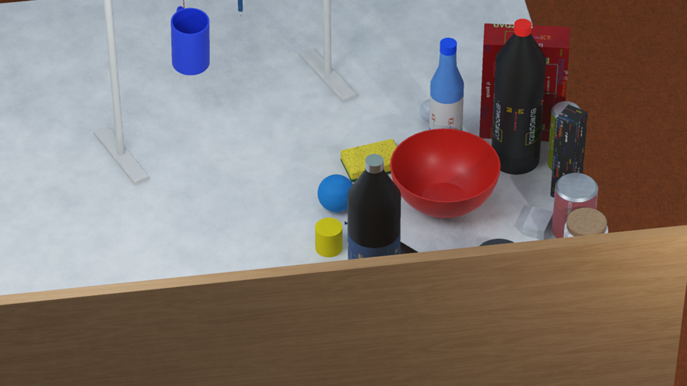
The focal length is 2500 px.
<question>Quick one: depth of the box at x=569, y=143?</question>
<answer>434 centimetres</answer>
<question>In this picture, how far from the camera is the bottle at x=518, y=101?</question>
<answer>437 centimetres</answer>
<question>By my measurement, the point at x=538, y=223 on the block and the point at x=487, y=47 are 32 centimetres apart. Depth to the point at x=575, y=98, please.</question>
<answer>593 centimetres</answer>
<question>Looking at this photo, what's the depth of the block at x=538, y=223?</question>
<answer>430 centimetres</answer>
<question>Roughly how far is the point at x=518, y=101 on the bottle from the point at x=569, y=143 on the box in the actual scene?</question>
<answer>12 centimetres</answer>
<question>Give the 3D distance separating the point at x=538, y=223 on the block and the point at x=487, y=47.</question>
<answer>32 centimetres</answer>
